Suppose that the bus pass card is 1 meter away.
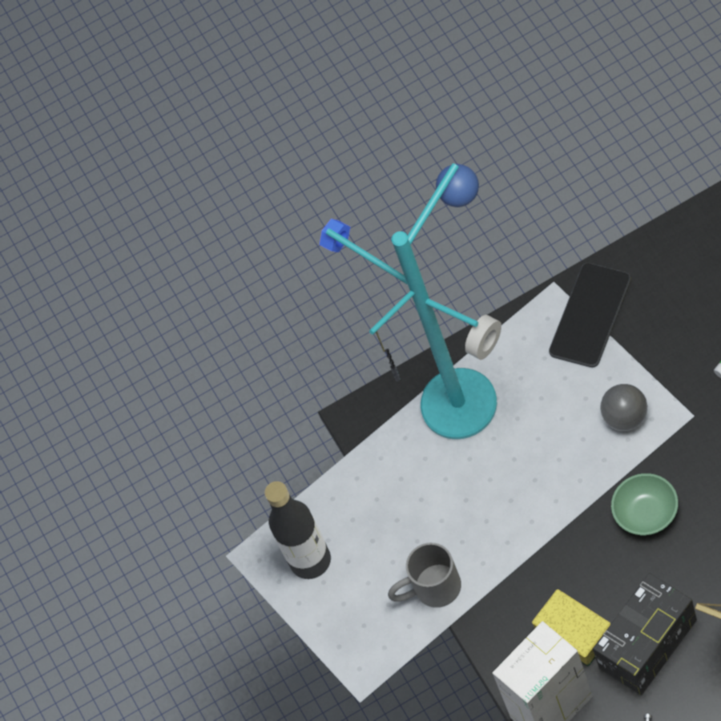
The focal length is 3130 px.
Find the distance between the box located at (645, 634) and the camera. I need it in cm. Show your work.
Real size ≈ 14.4 cm
Edges: (613, 677), (677, 590)
Size in the image = sqrt((677 - 613)^2 + (677 - 590)^2) = 108 px
Depth = focal length * real size / size in the image = 3130 * 14.4 / 108 = 417.3 cm
